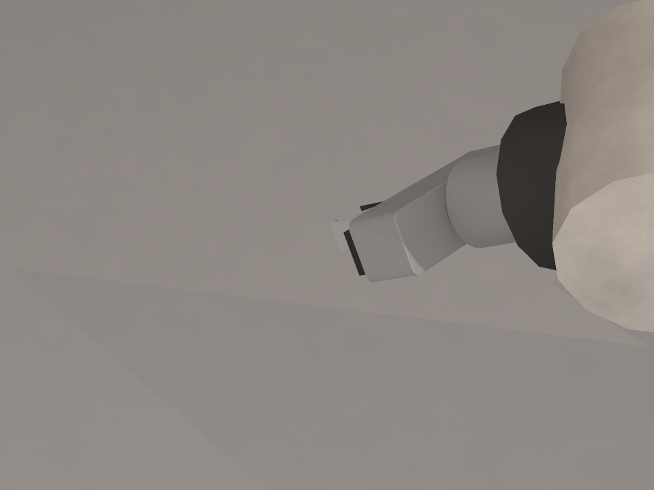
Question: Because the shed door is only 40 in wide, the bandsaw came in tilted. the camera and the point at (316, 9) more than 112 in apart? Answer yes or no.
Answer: No

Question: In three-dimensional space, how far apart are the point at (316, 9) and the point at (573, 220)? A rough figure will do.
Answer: Around 63 in

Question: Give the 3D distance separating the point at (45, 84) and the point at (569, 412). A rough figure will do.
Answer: Around 35 in

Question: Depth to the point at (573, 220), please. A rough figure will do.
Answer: Around 24 in

